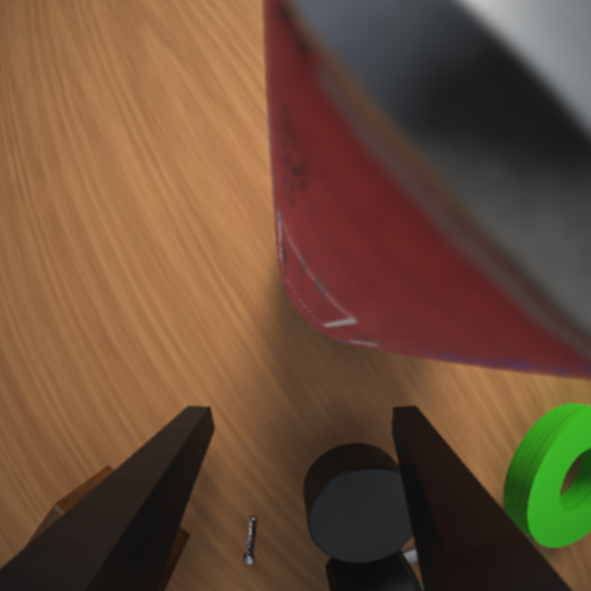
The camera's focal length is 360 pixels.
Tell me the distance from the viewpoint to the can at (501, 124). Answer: Approximately 10 mm.
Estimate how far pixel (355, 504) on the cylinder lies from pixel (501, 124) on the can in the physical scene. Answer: Approximately 113 mm.
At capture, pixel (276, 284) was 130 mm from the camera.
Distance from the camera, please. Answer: 130 mm.
